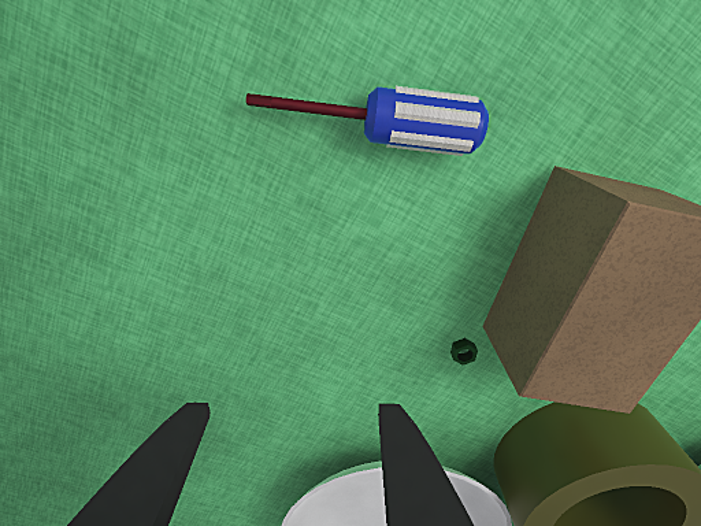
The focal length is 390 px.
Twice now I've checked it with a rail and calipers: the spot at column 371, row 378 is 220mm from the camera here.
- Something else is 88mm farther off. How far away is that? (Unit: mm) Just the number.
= 308
